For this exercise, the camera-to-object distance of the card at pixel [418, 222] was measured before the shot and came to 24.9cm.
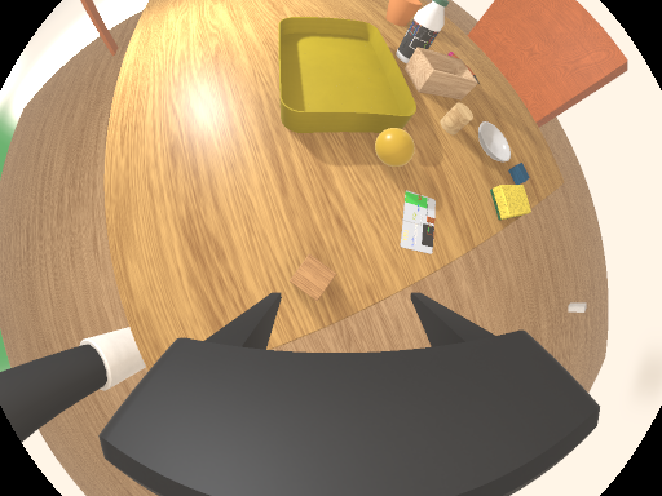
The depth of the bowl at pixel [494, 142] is 29.5cm.
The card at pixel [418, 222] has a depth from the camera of 24.9cm.
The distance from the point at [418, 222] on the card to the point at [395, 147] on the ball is 8.9cm.
